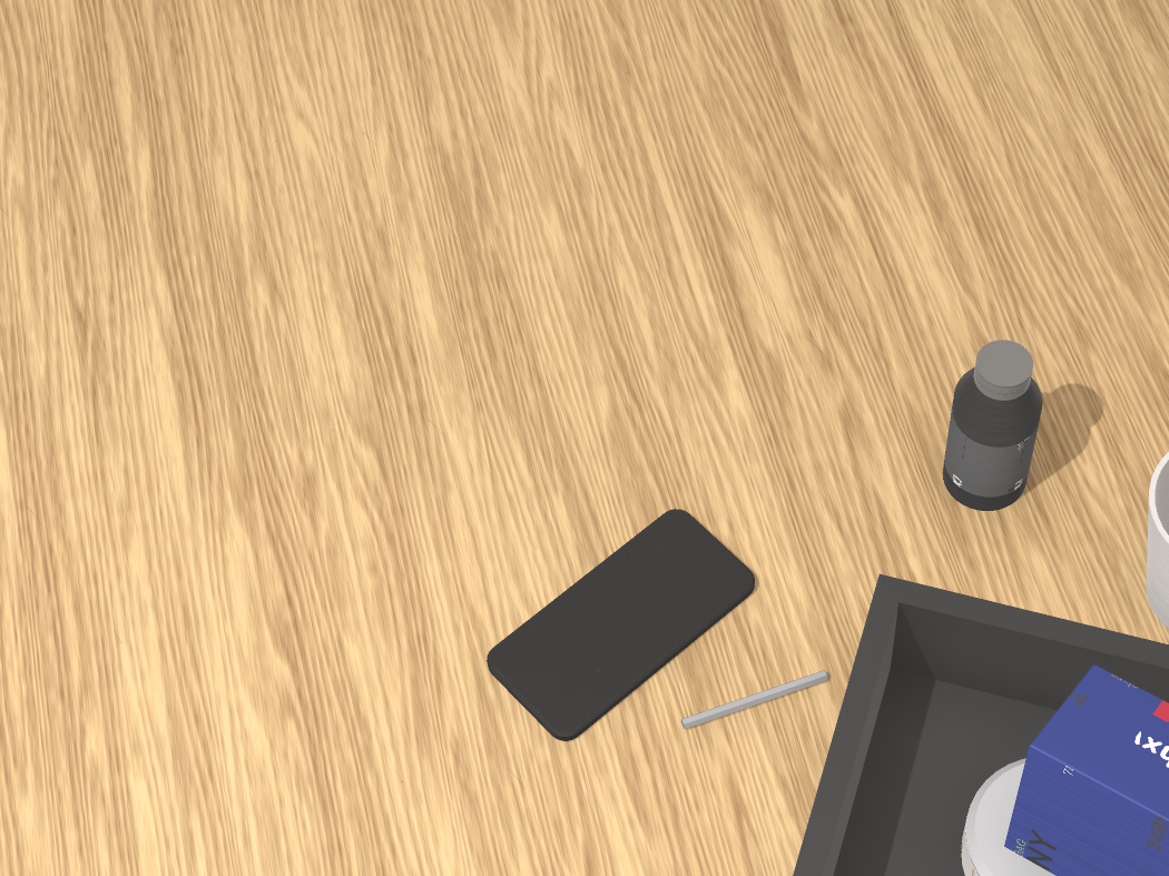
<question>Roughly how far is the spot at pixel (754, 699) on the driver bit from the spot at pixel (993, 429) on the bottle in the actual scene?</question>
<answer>about 19.1 cm</answer>
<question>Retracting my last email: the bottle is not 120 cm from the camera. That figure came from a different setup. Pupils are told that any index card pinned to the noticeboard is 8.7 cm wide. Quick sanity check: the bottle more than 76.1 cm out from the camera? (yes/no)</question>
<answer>yes</answer>
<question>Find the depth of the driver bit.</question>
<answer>about 113 cm</answer>
